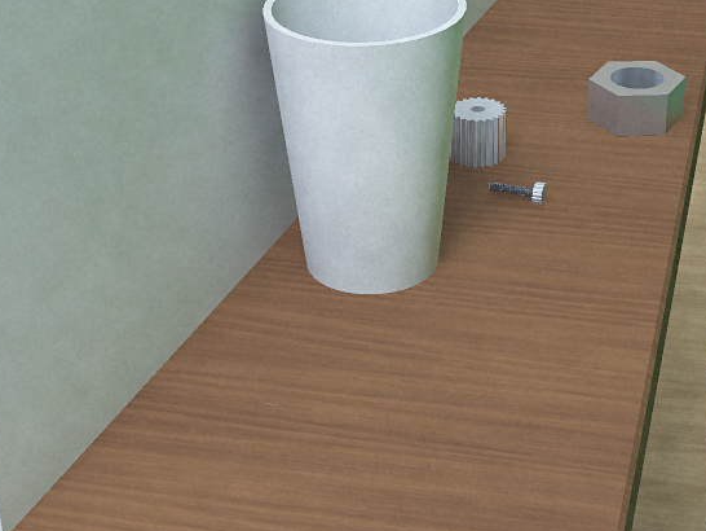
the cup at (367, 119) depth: 61 cm
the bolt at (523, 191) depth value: 71 cm
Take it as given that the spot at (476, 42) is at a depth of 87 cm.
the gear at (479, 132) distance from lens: 74 cm
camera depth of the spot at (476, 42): 87 cm
